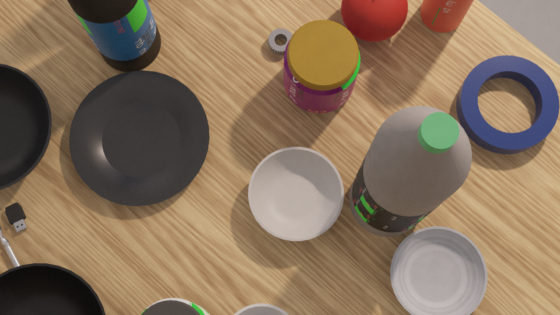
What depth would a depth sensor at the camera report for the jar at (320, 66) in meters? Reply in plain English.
I'd say 0.852 m.
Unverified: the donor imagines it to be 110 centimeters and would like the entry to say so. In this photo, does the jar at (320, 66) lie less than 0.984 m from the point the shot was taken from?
yes
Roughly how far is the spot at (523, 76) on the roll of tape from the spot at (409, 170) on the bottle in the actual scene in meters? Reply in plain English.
About 0.346 m apart.
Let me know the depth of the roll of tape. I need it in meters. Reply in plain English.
The depth is 0.93 m.
